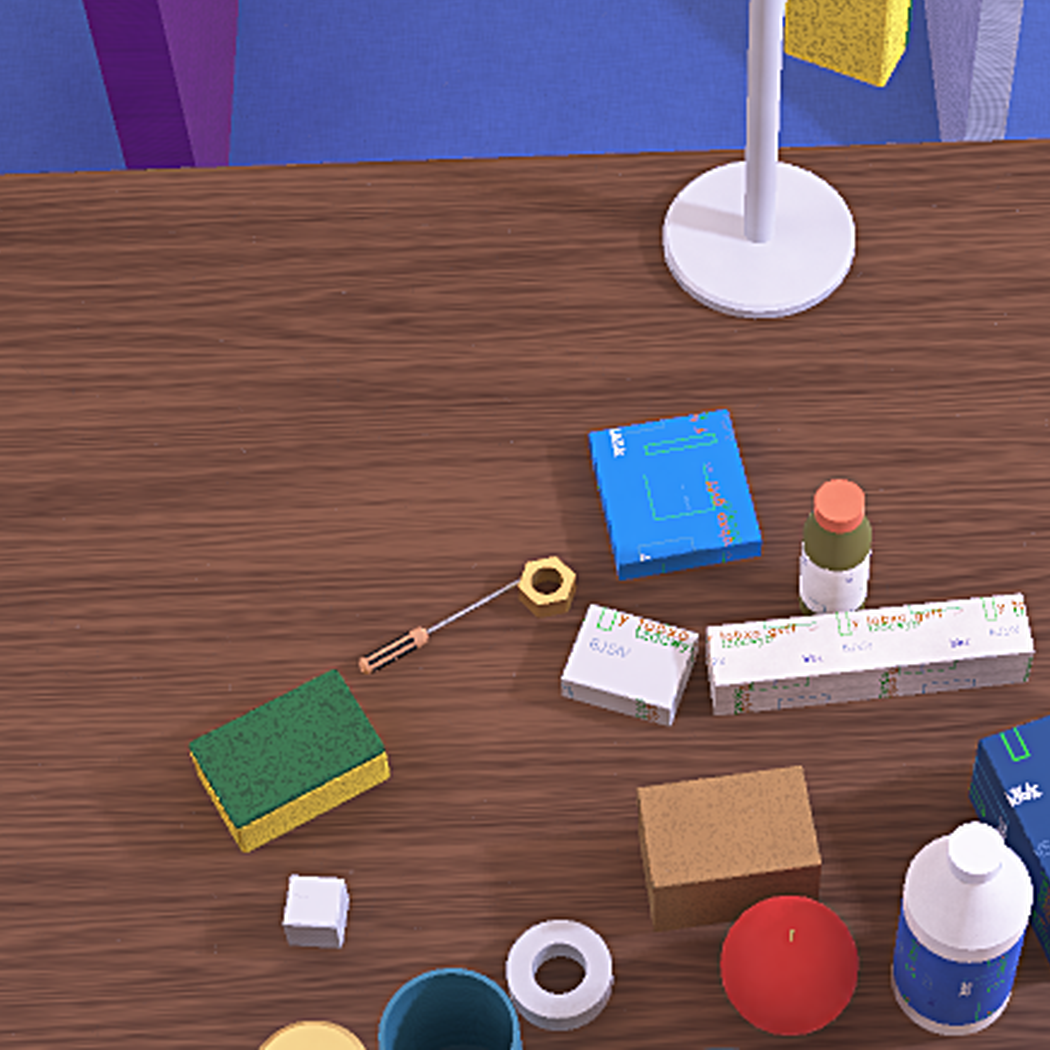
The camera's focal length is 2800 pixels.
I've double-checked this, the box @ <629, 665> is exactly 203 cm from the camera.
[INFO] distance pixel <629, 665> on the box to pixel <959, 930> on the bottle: 36 cm
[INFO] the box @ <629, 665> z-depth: 203 cm
